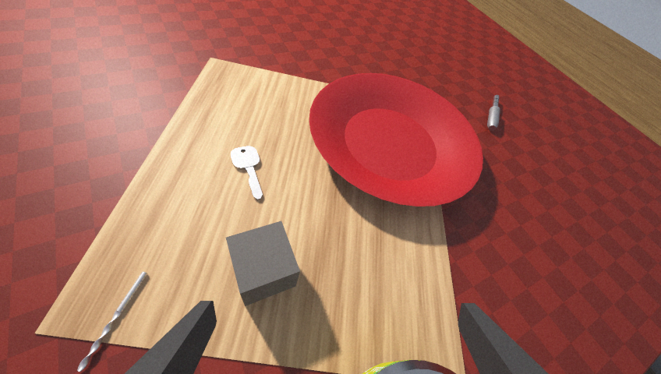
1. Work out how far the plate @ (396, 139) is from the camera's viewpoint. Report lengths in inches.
10.8 inches from the camera.
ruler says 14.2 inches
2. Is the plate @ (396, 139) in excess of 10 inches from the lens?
Yes.
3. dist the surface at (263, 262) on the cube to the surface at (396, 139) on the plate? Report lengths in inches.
I get 9.3 inches.
